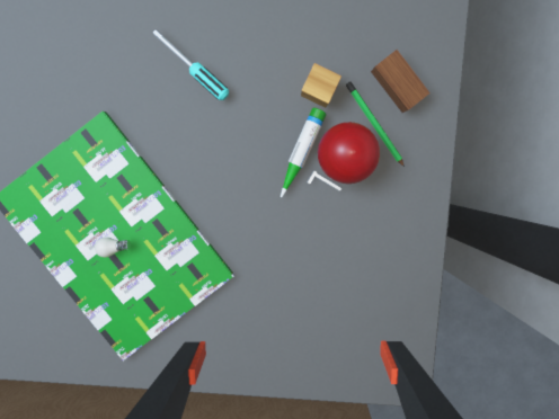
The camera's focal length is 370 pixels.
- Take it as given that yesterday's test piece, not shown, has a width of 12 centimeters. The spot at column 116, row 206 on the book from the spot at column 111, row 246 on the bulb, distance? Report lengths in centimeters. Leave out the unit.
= 4.6
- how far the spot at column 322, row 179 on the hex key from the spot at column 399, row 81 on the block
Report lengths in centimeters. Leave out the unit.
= 13.7
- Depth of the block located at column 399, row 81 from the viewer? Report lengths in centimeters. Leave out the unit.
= 39.6
